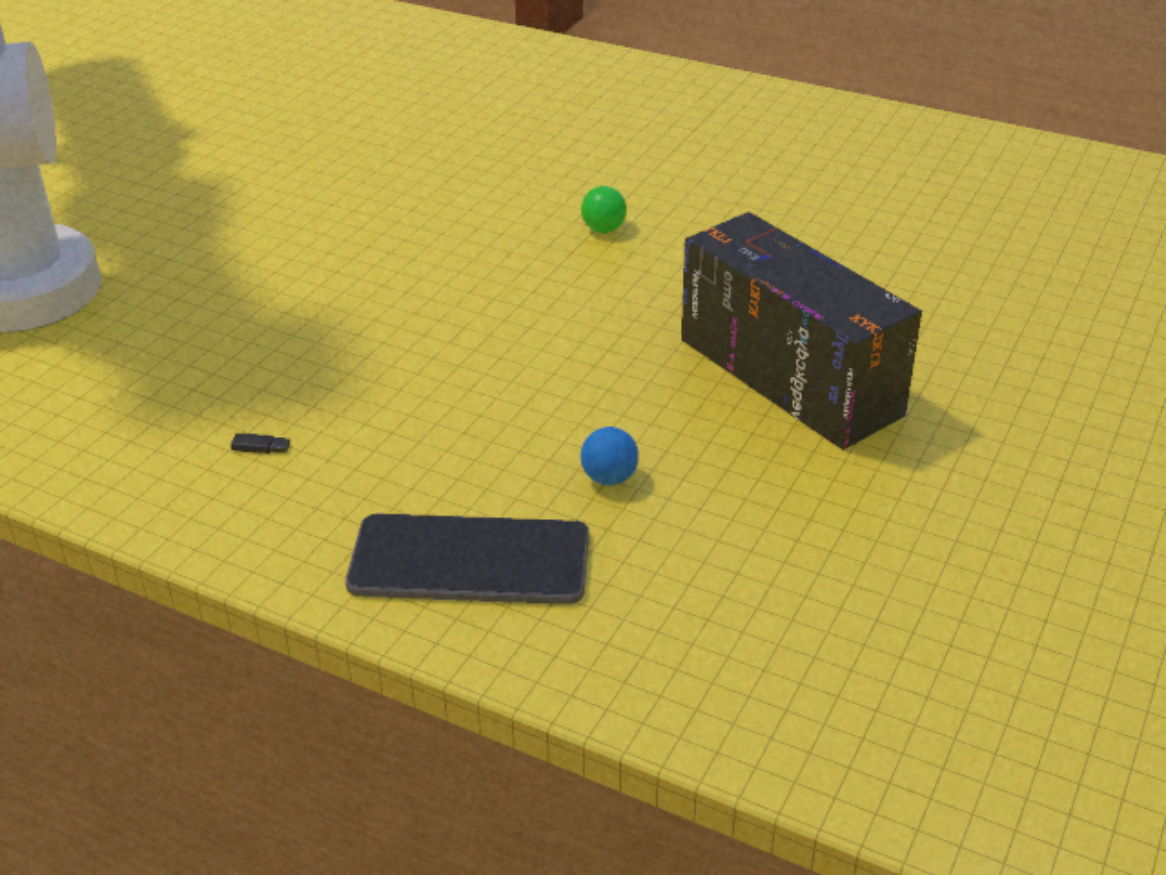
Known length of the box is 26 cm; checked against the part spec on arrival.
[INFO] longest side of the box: 26 cm
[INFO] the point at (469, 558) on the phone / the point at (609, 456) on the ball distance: 16.1 cm
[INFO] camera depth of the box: 138.3 cm
